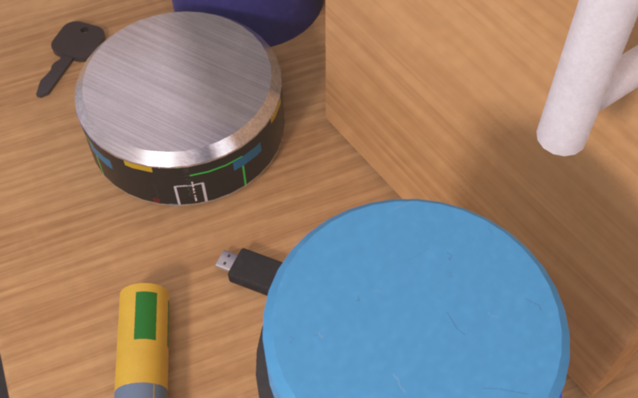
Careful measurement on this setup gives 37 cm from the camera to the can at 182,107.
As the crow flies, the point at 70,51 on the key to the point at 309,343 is 30.8 cm.
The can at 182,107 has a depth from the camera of 37 cm.
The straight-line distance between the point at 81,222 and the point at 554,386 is 26.2 cm.
